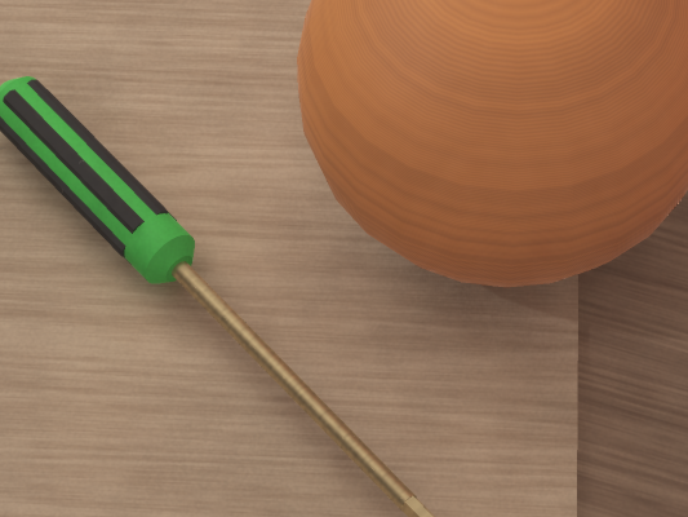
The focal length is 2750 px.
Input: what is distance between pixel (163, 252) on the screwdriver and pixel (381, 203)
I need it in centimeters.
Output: approx. 5.3 cm
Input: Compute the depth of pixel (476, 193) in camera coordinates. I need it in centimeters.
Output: approx. 51.4 cm
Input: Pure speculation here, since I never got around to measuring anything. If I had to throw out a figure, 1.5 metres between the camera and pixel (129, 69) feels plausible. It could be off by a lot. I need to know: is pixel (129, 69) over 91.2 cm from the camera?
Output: no
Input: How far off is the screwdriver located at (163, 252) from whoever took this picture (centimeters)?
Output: approx. 55.6 cm
